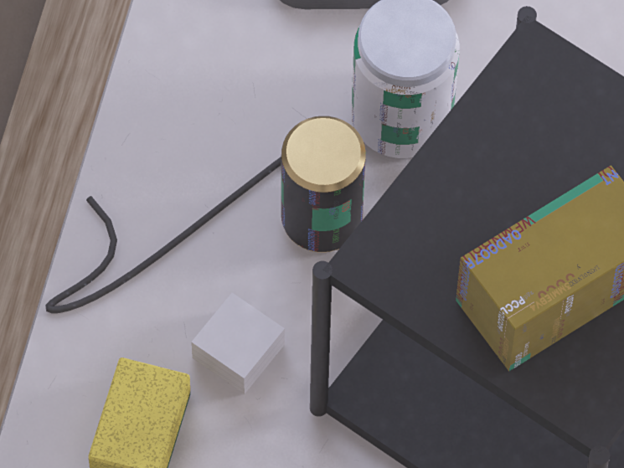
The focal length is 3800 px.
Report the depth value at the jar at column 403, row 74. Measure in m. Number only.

2.97

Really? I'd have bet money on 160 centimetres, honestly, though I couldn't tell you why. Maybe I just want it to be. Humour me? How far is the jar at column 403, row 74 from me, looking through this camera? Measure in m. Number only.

2.97

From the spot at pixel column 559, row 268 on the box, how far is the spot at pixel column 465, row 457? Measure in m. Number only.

0.33

